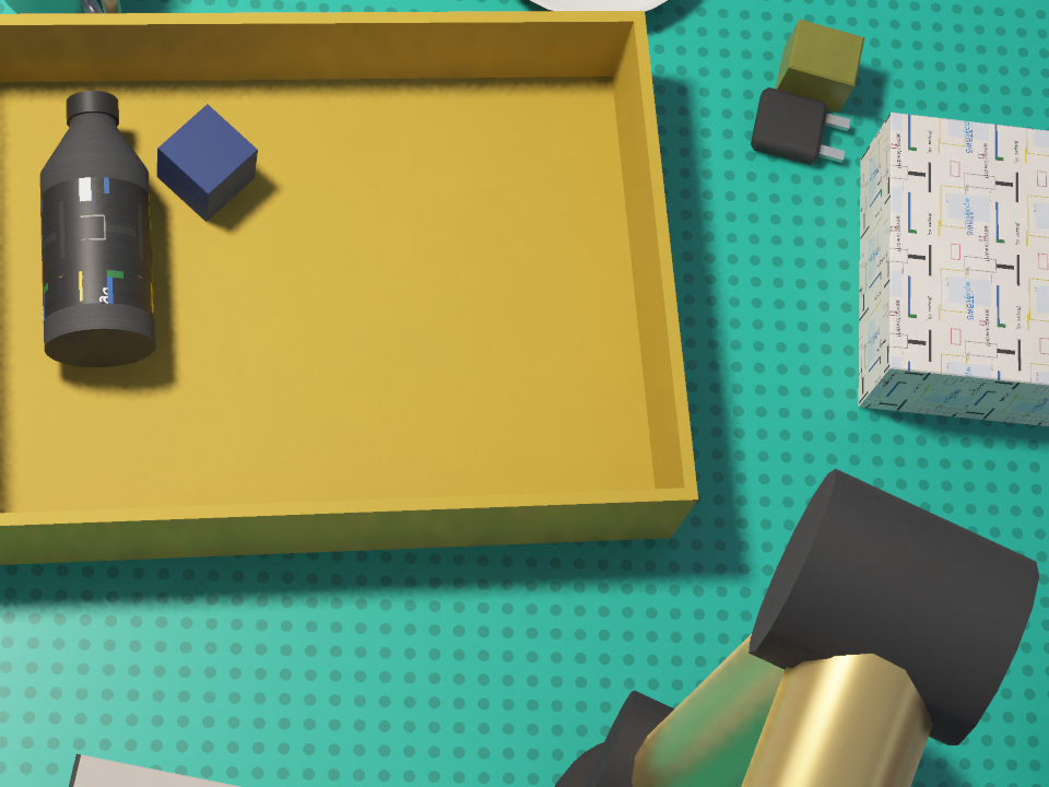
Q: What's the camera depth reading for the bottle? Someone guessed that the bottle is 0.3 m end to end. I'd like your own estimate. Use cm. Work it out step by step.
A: Physical span ≈ 15.8 cm
Edge pixels: (91, 91), (100, 366)
Apparent span = sqrt((100 - 91)^2 + (366 - 91)^2) = 275 px
Focal length ≈ 2580 px
Depth = focal length * physical span / apparent span = 2580 * 15.8 / 275 = 148.2 cm
